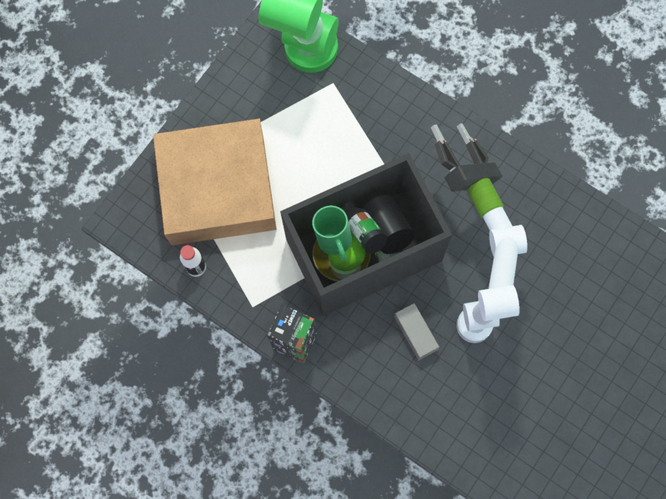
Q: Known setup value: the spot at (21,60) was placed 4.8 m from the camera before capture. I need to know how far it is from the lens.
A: 4.8 m
